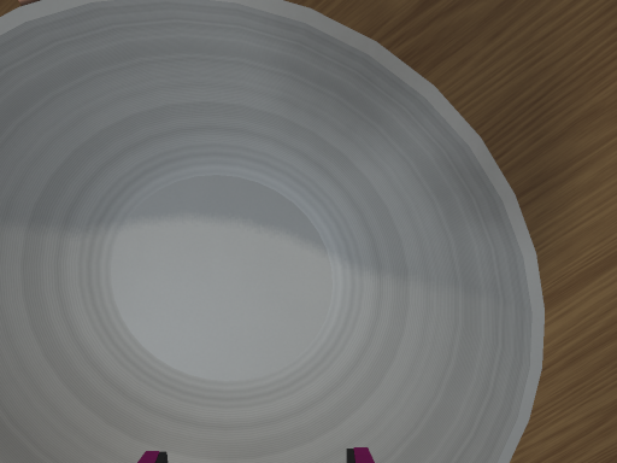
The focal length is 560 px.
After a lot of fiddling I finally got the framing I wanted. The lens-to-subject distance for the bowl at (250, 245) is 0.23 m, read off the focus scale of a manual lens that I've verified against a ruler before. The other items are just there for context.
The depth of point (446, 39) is 0.209 m.
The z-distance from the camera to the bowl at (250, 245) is 0.23 m.
